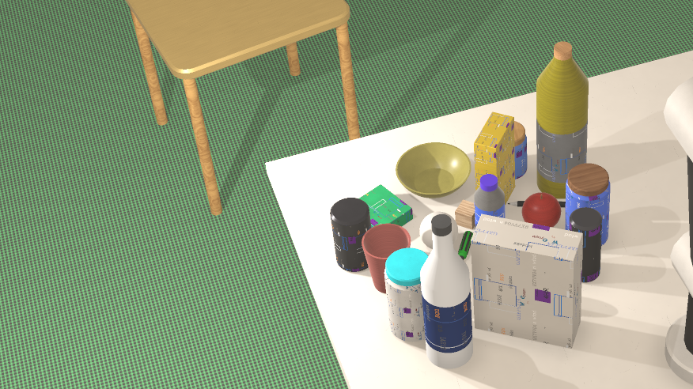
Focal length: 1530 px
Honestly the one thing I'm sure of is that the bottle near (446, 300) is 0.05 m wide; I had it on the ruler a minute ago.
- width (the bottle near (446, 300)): 0.05 m
